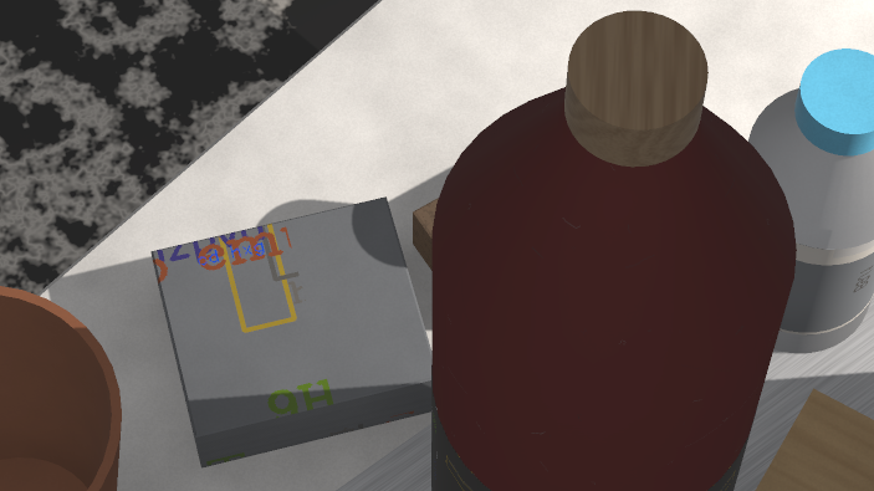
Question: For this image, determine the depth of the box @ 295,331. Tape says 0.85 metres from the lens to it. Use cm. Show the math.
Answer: Distance = 85.0 cm (as stated)
No estimate is needed, so the answer is 85.0 cm.
